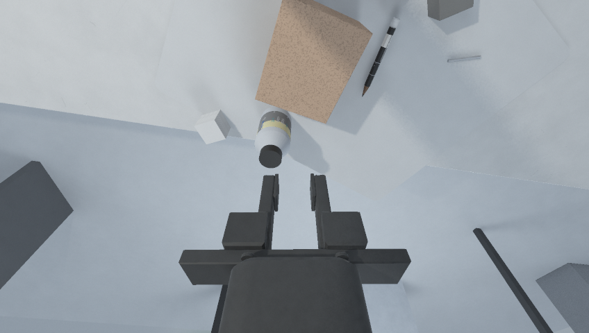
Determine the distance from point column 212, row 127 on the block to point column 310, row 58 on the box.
~184 mm
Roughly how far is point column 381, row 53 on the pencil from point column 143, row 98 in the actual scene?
~359 mm
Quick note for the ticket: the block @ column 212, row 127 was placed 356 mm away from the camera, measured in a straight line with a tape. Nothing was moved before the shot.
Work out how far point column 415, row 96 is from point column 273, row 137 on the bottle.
~227 mm
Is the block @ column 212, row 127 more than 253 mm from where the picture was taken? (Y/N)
Y
